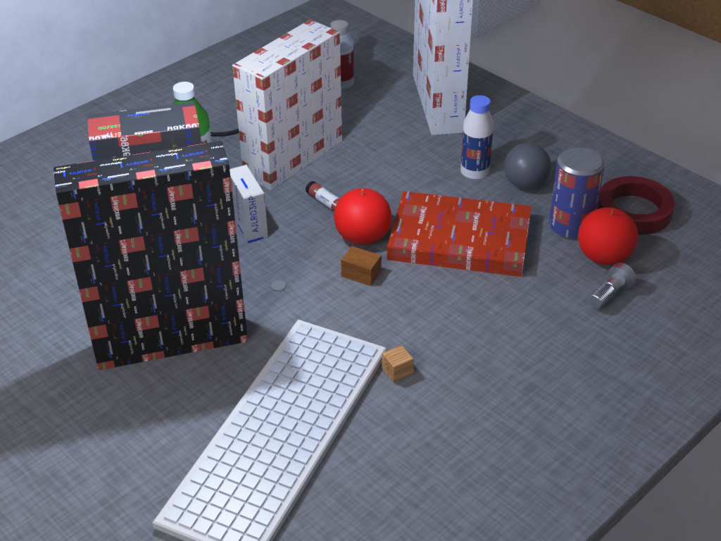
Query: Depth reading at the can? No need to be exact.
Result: Roughly 1.6m.
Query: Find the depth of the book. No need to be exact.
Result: Roughly 1.6m.
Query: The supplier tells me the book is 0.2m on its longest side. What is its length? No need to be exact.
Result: 0.2m.
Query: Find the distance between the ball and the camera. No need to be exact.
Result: Roughly 1.7m.
